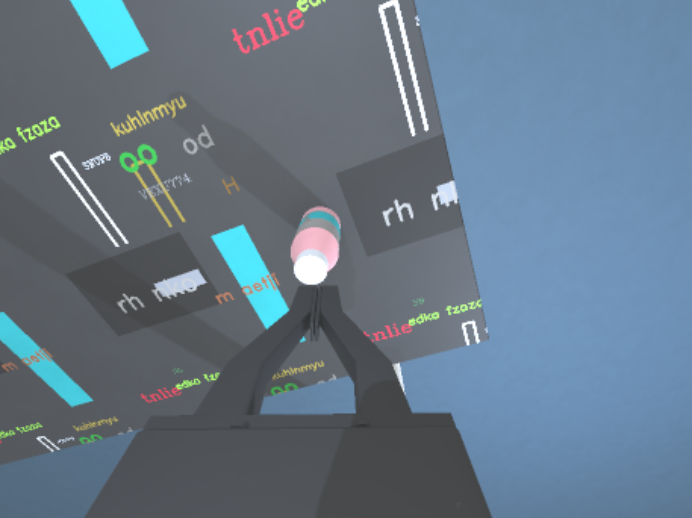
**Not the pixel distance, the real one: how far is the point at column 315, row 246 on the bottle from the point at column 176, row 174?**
195 mm

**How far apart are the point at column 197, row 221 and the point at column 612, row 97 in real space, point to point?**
1343 mm

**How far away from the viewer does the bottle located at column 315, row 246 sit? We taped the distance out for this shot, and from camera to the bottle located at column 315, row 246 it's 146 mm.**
146 mm

